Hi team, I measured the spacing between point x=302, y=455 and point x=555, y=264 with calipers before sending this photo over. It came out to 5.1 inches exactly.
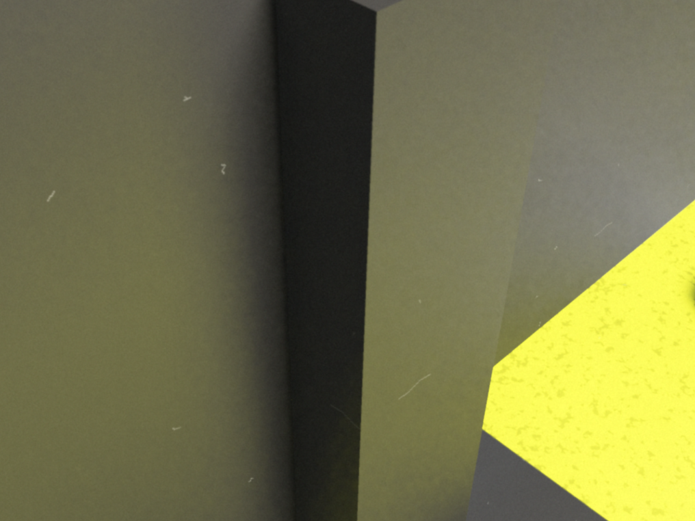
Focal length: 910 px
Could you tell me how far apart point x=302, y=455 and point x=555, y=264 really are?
5.1 inches, as you mentioned.
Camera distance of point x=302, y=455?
It's 9.8 inches away.
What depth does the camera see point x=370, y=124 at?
Depth: 6.4 inches.
